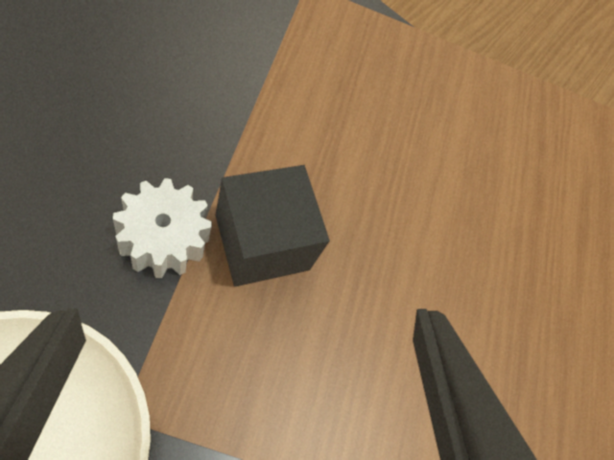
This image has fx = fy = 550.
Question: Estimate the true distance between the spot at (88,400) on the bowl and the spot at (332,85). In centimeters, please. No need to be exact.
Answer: 22 centimeters

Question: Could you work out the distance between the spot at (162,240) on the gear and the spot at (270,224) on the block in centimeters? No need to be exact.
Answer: 5 centimeters

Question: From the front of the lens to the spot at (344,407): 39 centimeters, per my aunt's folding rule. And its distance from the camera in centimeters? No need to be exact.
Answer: 39 centimeters

